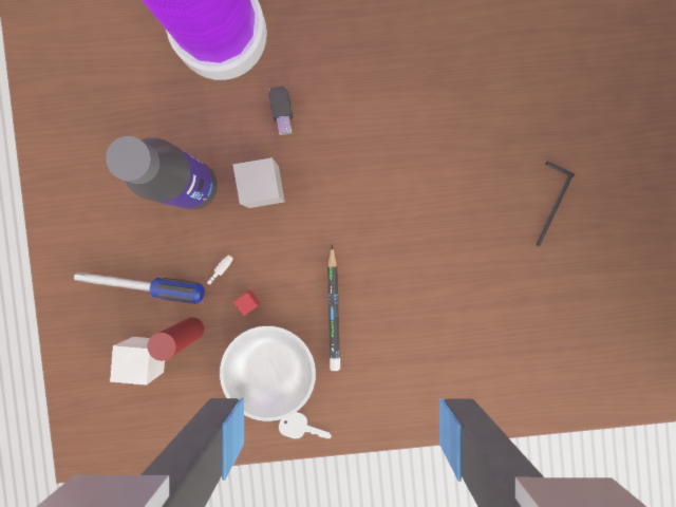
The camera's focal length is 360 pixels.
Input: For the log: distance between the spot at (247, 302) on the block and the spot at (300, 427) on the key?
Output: 13.5 cm.
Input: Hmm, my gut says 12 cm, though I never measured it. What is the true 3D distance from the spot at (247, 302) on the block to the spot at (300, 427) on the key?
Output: 13.5 cm.
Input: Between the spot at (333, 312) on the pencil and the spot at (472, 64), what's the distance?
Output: 27.6 cm.
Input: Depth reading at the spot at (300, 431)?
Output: 35.7 cm.
